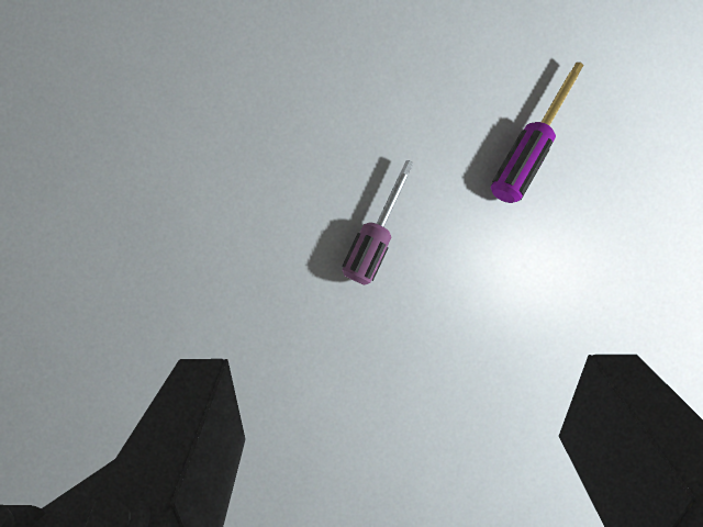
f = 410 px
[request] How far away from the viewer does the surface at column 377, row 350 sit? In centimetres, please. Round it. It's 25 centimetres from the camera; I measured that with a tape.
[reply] 25
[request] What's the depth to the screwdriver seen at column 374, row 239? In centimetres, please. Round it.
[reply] 22
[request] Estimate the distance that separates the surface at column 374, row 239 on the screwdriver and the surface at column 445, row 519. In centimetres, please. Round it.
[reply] 20
